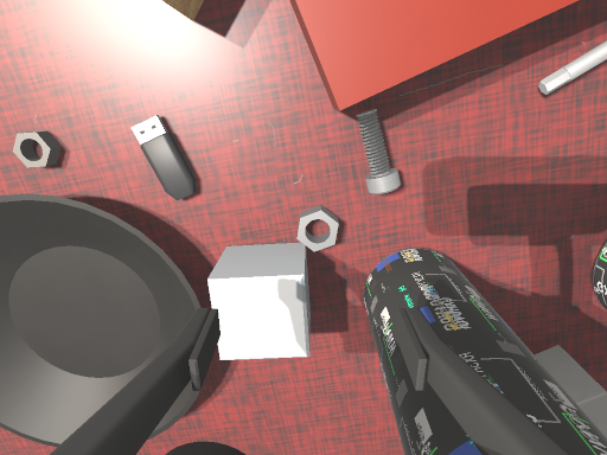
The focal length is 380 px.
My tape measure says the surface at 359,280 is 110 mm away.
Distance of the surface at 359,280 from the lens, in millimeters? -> 110 mm
